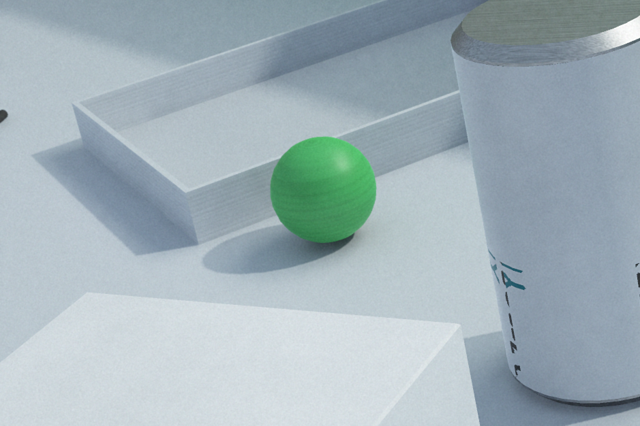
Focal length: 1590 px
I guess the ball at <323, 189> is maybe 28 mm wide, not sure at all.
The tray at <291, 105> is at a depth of 792 mm.
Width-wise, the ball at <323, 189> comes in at 41 mm.
